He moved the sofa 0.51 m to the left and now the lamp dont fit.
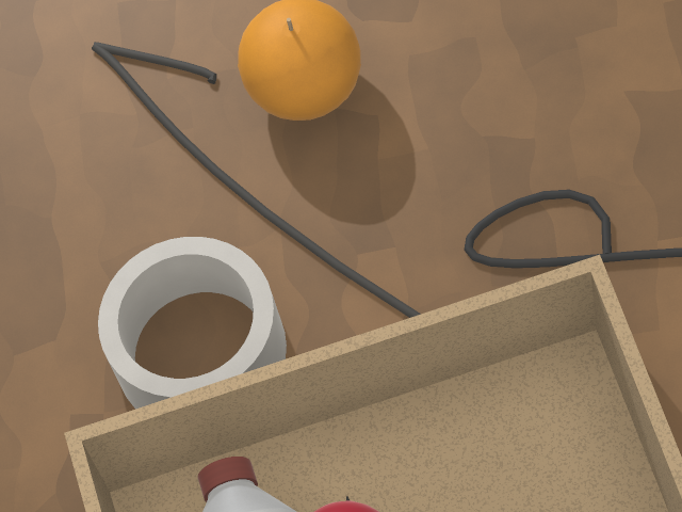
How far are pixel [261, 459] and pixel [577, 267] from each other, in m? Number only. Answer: 0.21
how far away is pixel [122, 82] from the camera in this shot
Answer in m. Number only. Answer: 1.56
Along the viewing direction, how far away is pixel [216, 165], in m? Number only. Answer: 1.52
